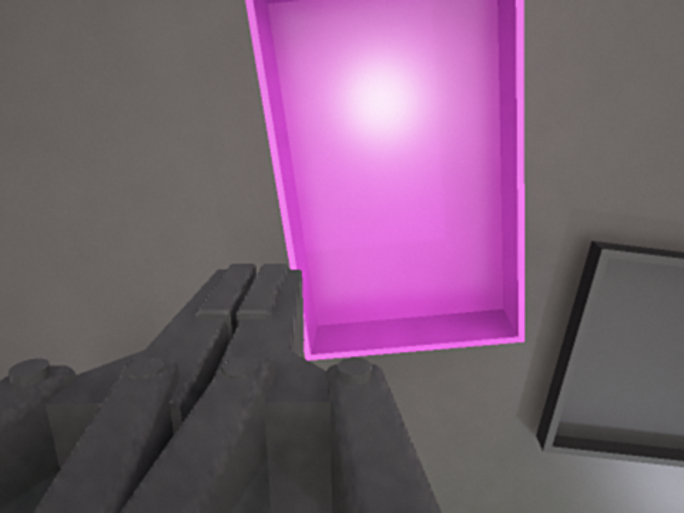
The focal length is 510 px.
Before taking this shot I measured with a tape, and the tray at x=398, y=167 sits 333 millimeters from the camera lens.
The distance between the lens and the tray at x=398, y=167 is 333 millimeters.
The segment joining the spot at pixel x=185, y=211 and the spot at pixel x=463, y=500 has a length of 327 millimeters.
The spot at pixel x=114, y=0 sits 314 millimeters from the camera.
